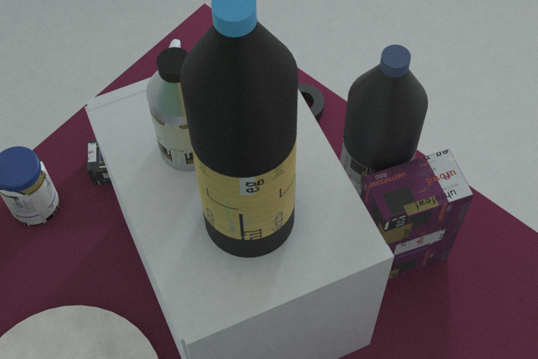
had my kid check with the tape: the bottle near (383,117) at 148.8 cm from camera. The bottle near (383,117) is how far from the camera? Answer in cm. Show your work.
Distance = 148.8 cm, as given
Answer: 148.8 cm
